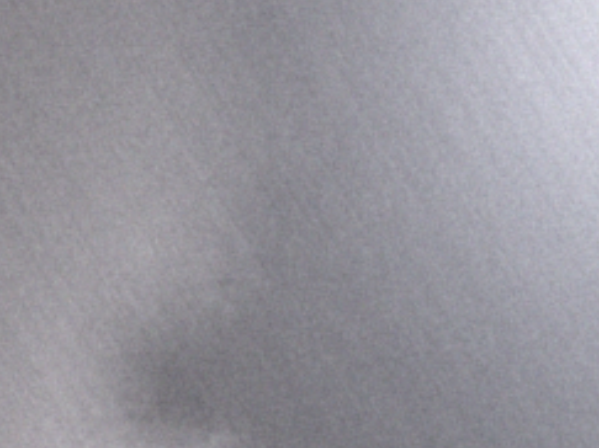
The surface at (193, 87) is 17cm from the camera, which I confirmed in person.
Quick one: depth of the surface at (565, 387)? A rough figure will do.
The camera is 16cm from the surface at (565, 387).

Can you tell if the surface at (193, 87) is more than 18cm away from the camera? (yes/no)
No

